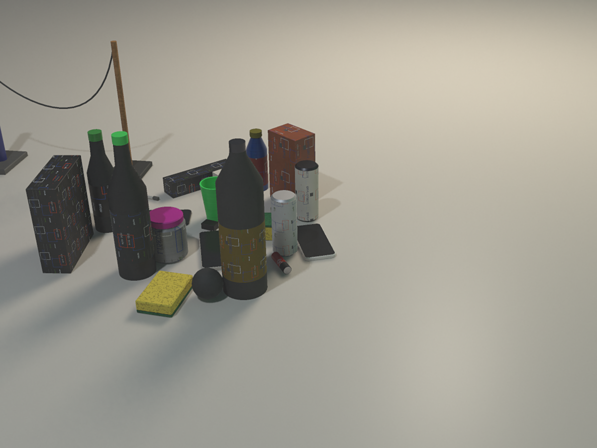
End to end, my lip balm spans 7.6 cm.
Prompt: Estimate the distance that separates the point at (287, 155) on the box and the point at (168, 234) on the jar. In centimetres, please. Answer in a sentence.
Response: The distance from the point at (287, 155) on the box to the point at (168, 234) on the jar is 36 cm.

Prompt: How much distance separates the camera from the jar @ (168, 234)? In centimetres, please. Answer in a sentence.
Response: The range from the camera to the jar @ (168, 234) is 156 cm.

